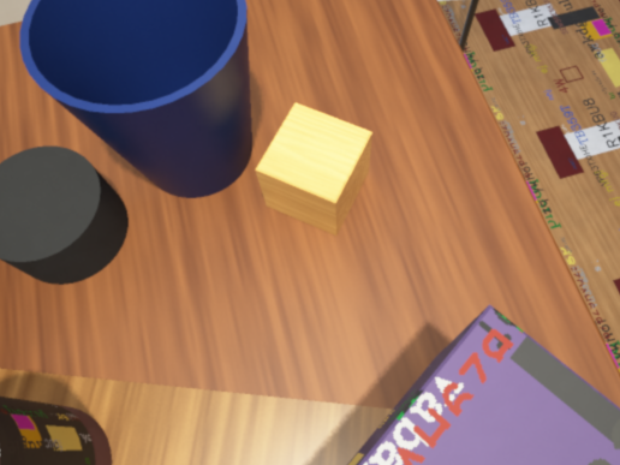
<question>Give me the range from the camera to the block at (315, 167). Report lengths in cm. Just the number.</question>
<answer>20.9</answer>
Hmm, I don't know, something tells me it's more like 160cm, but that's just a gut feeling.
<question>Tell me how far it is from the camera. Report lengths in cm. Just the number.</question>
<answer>20.9</answer>
